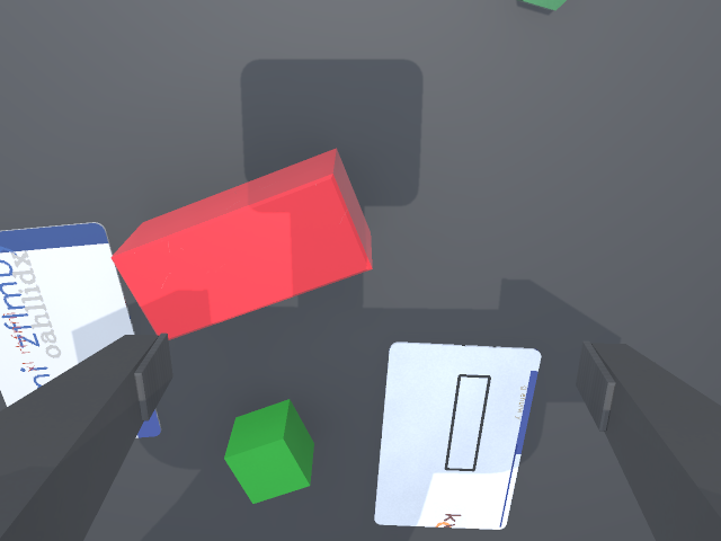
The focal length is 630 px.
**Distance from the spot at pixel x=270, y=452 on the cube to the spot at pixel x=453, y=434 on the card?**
About 7 cm, straight-line.

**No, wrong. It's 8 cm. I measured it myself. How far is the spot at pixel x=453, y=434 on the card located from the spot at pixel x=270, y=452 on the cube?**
Straight line: 8 cm.

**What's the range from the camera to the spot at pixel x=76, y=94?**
21 cm from the camera.

